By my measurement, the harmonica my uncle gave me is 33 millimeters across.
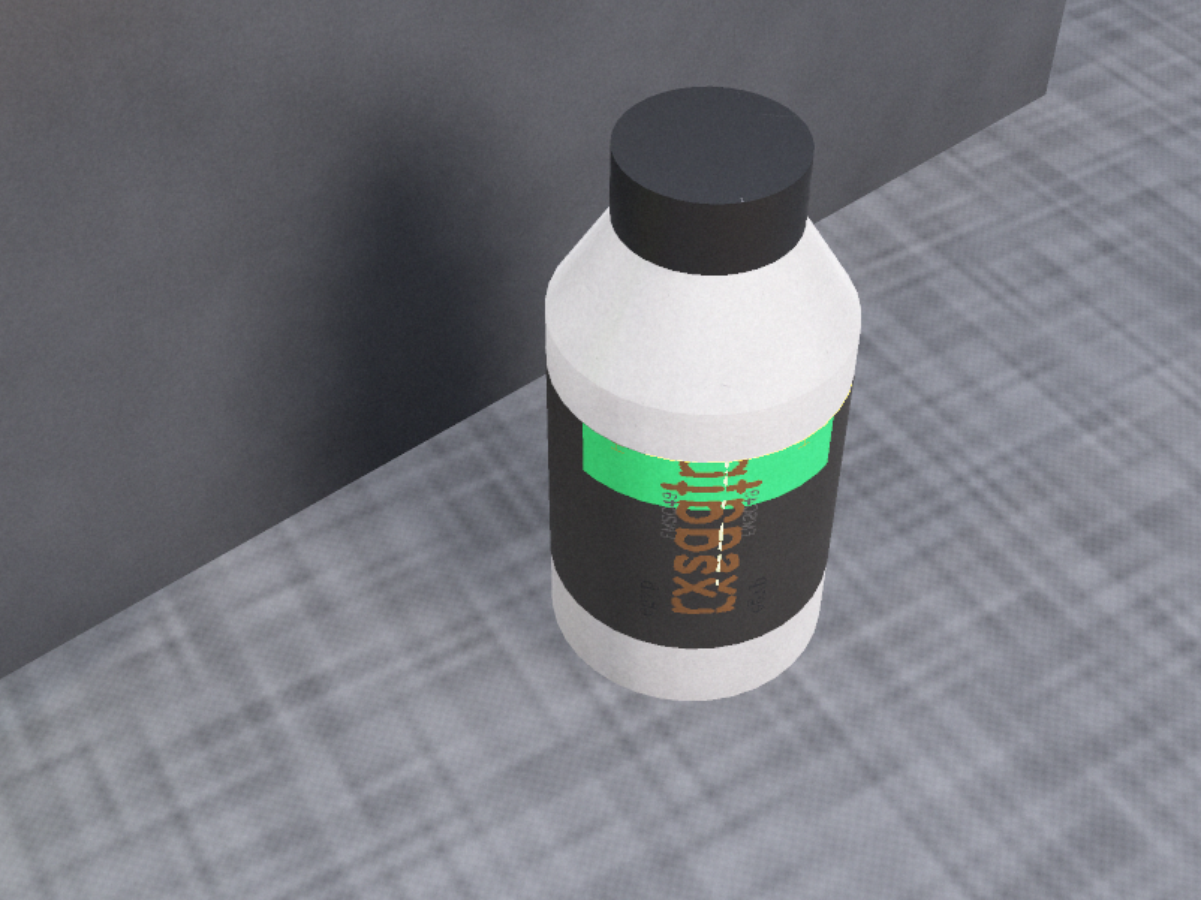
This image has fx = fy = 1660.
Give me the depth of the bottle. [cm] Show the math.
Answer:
True size ≈ 4.8 cm
Endpoints: (547, 393), (851, 393)
Size in the image = 851 - 547 = 304 px
Distance from the camera = focal length × true size / size in the image = 1660 × 4.8 / 304 = 26.2 cm
